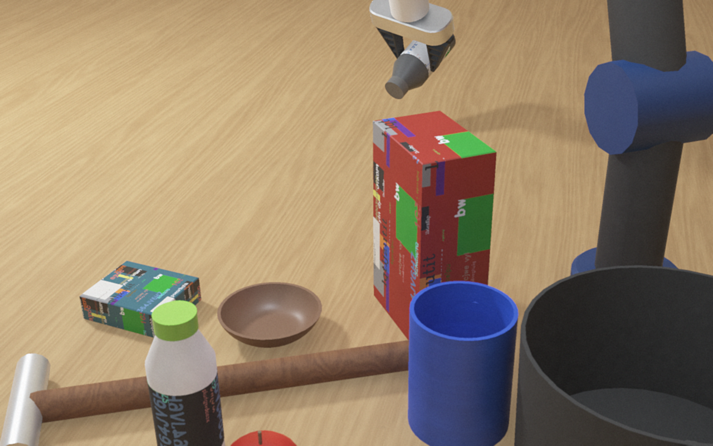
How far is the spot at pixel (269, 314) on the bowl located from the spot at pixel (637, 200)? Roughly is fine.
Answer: 34 centimetres
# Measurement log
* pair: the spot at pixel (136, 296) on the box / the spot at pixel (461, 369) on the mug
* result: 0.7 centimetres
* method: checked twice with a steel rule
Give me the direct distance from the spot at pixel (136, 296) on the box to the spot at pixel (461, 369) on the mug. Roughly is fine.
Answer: I think there's been a mix-up: it looks like 33 centimetres, not 0.7 centimetres.
